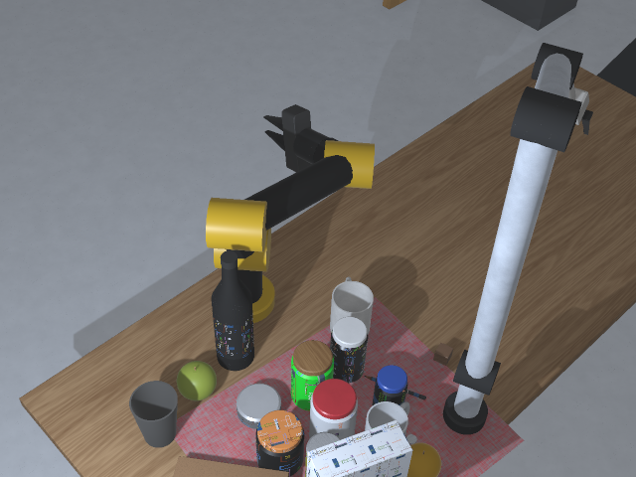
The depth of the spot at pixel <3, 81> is 340 centimeters.
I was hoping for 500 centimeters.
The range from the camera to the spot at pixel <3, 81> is 340 centimeters.
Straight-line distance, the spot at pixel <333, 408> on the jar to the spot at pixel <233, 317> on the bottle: 25 centimeters.
